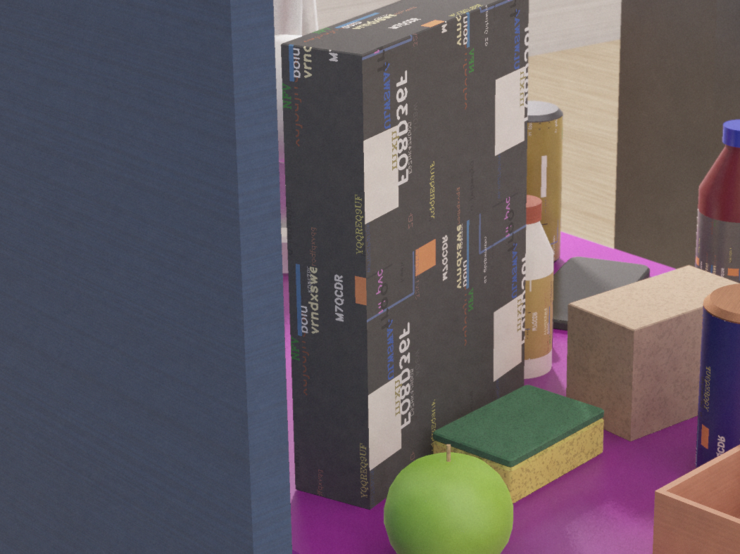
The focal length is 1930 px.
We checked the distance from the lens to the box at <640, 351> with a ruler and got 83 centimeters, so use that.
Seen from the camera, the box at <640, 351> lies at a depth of 83 centimeters.
